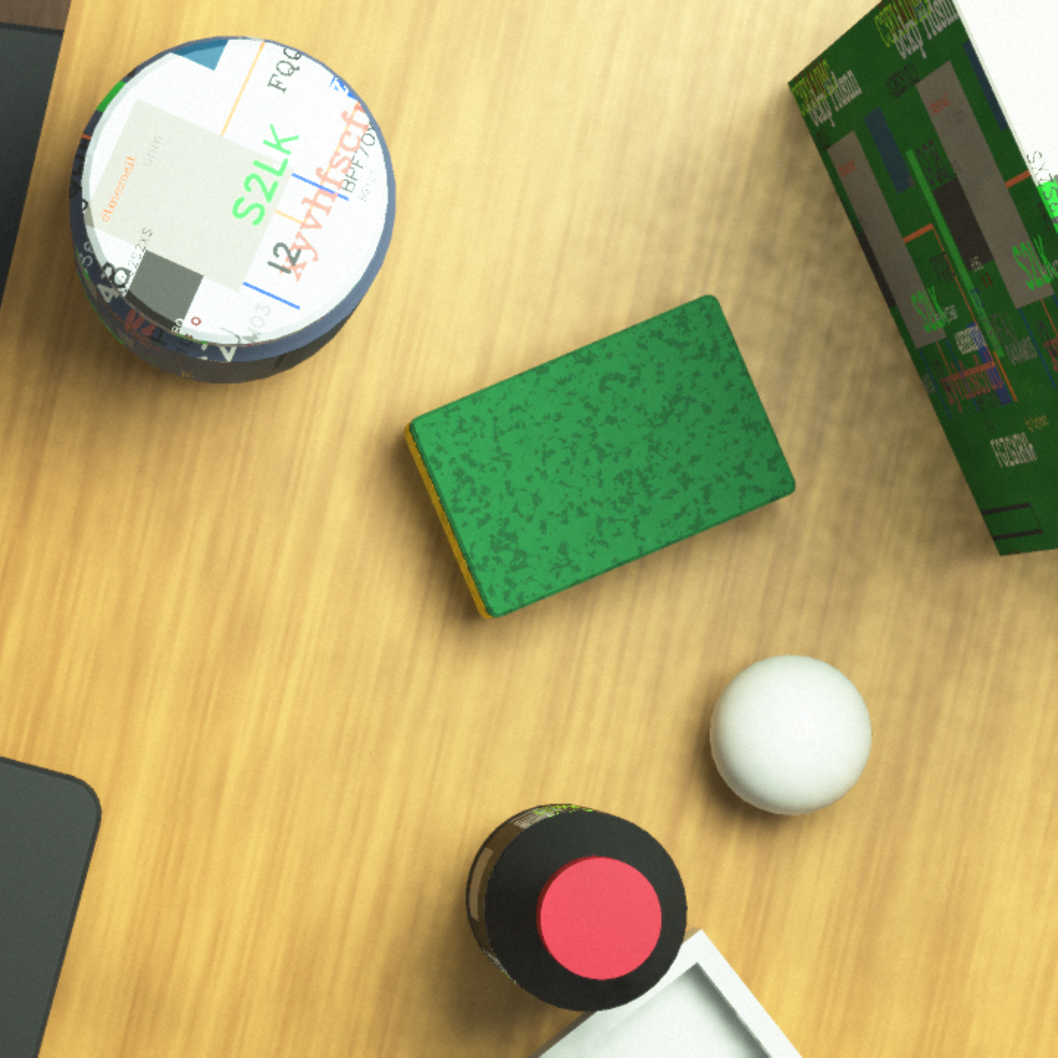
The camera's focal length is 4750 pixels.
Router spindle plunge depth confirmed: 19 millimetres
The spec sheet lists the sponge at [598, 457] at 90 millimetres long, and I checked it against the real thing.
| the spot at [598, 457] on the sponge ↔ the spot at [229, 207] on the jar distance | 142 millimetres. |
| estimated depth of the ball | 1241 millimetres. |
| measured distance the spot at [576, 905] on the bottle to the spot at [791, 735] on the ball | 100 millimetres. |
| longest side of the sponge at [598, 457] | 90 millimetres. |
